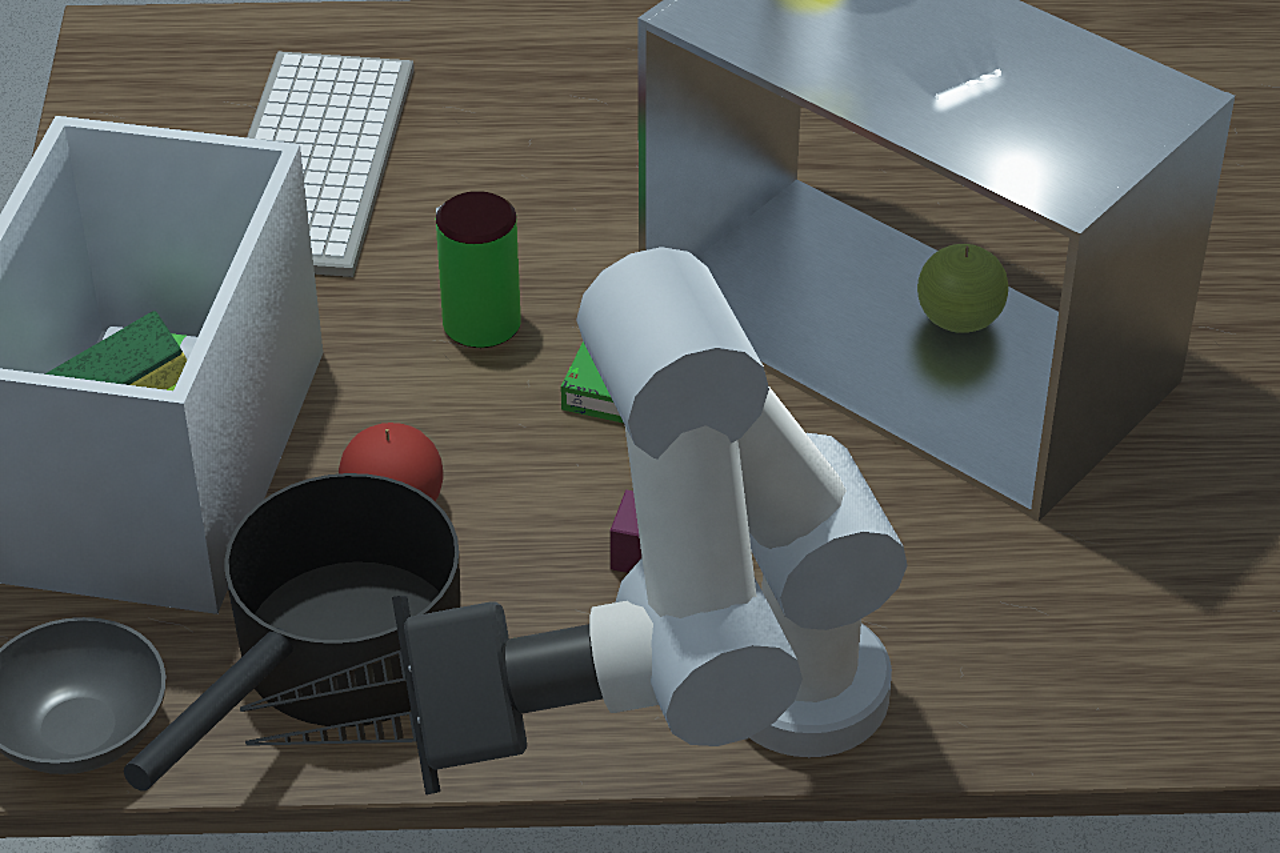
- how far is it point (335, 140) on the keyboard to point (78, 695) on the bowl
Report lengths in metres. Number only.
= 0.66
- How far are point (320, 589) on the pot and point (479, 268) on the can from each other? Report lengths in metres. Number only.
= 0.31
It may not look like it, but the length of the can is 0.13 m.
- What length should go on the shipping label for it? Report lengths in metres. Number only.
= 0.13
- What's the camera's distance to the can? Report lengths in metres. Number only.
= 2.17
